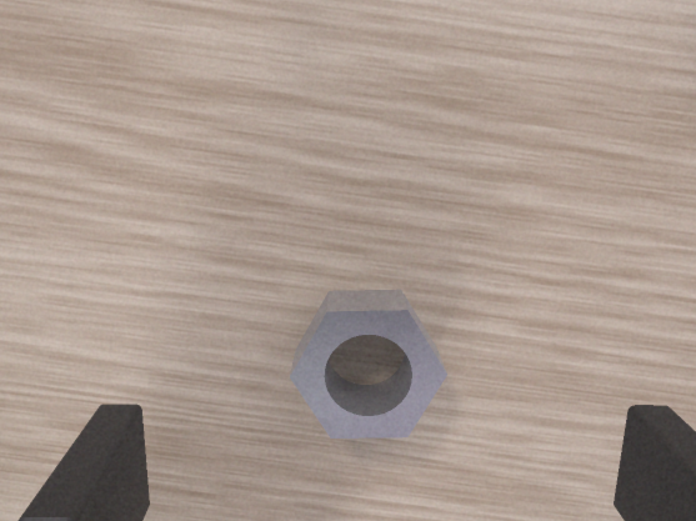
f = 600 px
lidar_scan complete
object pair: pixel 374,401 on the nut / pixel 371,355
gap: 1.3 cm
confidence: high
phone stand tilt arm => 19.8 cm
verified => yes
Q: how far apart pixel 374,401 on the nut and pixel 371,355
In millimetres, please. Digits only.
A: 13
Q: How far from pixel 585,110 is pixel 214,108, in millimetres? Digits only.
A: 90
